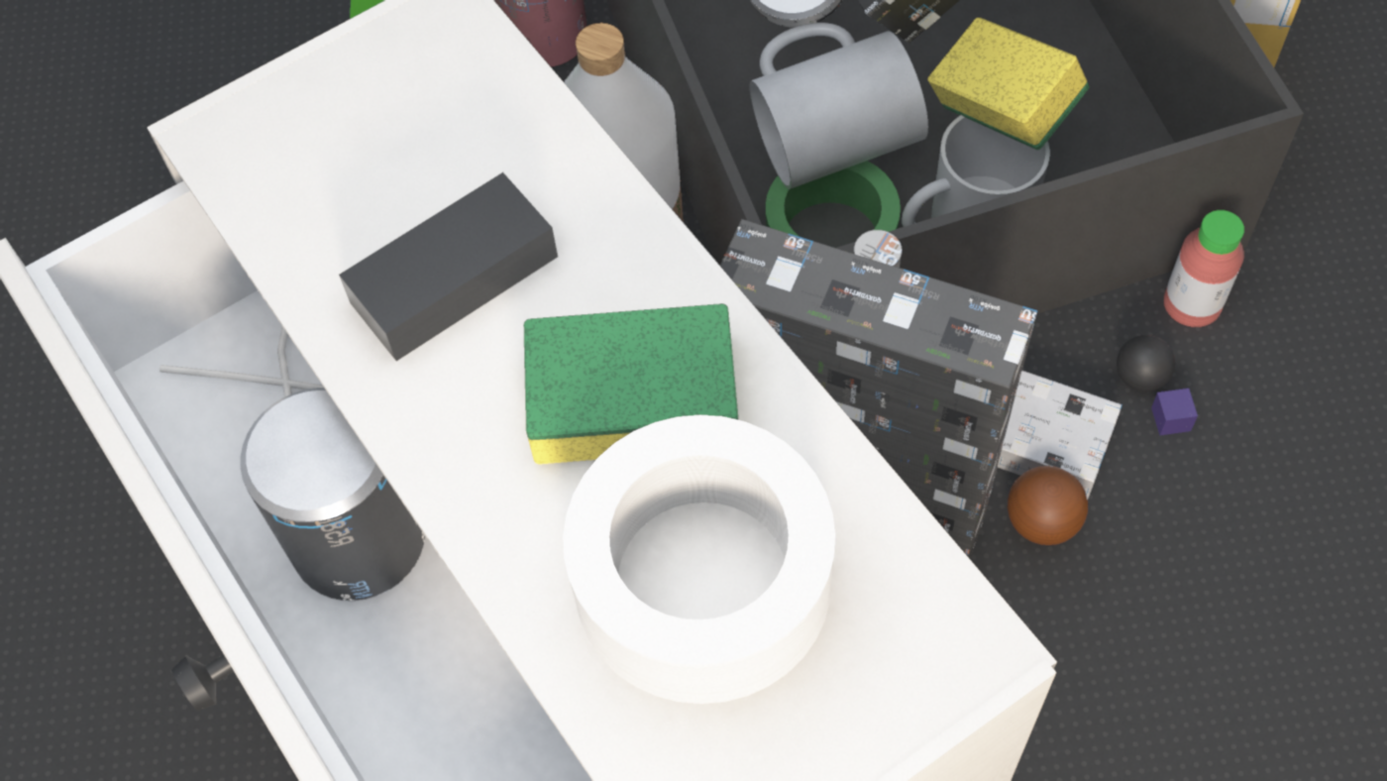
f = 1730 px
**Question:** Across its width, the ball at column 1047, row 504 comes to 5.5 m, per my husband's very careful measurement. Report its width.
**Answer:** It looks closer to 5.5 centimeters, so I'd double-check that 5.5 m.

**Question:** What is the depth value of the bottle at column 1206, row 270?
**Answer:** Approximately 127.9 centimeters.

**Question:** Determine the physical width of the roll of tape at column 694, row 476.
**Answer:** The roll of tape at column 694, row 476: about 11.3 centimeters.

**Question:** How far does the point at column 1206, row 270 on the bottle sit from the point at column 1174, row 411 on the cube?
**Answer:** Roughly 10.7 centimeters.

